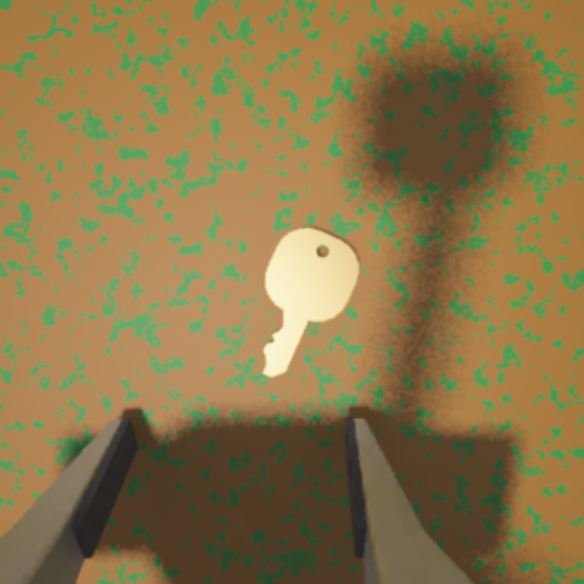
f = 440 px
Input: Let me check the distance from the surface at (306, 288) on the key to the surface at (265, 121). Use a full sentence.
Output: The Euclidean distance from the surface at (306, 288) on the key to the surface at (265, 121) measures 5.1 centimetres.
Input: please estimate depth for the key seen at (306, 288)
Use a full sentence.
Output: The key seen at (306, 288) has a depth from the camera of 12.9 centimetres.
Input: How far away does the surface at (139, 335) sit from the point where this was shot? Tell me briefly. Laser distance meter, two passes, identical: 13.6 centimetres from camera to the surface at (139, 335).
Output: The depth of the surface at (139, 335) is 13.6 centimetres.
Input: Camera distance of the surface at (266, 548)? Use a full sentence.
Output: The camera sees the surface at (266, 548) at a depth of 14.2 centimetres.
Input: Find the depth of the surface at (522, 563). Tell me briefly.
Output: The surface at (522, 563) sits 14 centimetres from the camera.
